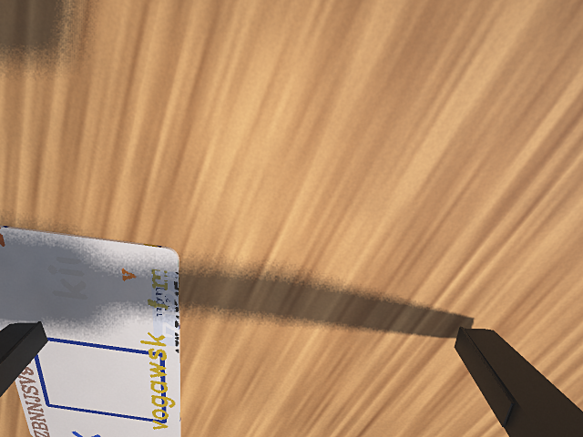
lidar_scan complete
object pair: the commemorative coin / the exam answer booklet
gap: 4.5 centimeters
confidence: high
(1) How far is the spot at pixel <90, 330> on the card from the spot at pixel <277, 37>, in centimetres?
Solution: 9.2 centimeters
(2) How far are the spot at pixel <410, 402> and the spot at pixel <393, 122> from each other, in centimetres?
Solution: 8.3 centimeters
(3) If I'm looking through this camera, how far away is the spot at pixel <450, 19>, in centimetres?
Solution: 6.4 centimeters
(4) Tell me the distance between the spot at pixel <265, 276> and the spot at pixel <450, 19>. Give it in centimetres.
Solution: 6.6 centimeters
